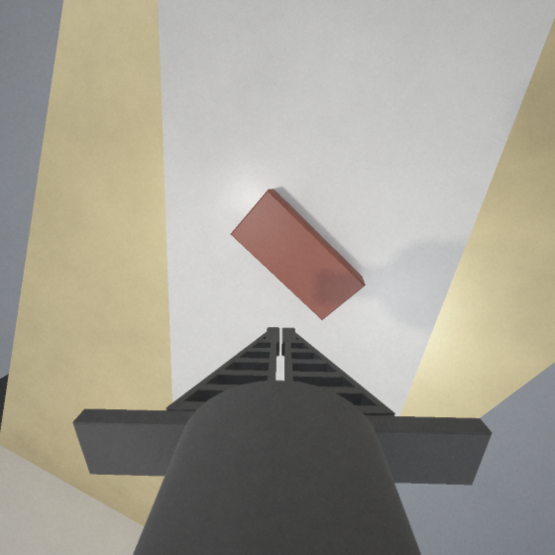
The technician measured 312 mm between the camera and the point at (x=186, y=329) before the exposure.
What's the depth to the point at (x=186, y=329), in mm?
312 mm

